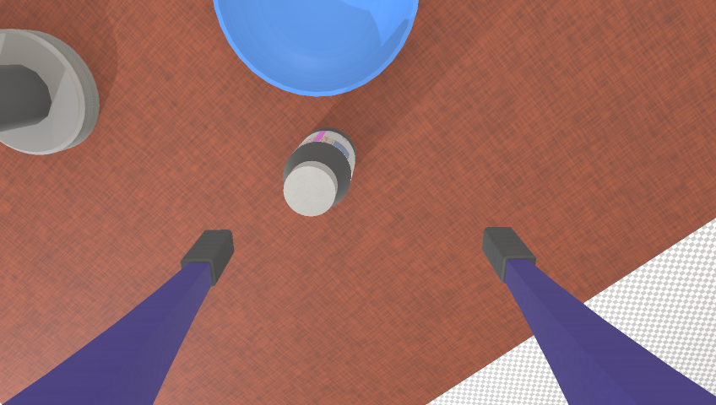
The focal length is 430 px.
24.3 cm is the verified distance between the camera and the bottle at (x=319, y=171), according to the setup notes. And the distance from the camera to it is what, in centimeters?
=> 24.3 cm.
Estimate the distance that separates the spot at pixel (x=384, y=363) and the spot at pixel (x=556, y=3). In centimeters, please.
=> About 32.2 cm.
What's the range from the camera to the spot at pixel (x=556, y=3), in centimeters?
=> About 29.5 cm.
